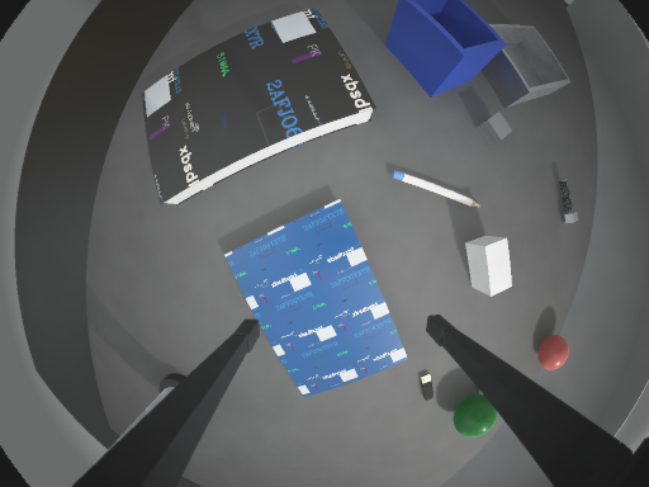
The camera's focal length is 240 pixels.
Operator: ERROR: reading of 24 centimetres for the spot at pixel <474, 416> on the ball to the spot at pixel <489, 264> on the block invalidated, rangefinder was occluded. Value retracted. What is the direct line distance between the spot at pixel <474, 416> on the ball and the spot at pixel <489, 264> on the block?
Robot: 20.5 centimetres
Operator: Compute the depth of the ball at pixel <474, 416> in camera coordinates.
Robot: 20.6 centimetres
